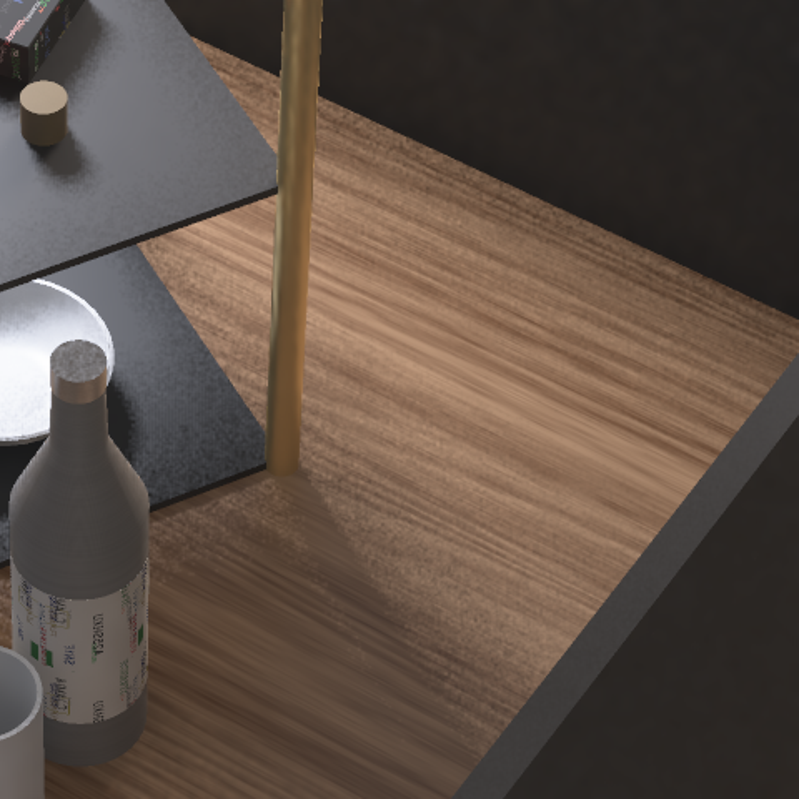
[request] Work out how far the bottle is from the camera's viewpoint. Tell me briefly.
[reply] 2.3 meters or so.
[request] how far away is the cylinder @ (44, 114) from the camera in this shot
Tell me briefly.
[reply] That's 2.4 meters.
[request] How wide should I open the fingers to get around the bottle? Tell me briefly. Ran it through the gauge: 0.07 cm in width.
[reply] Roughly 0.07 meters. The 0.07 cm figure must have the wrong number or unit.
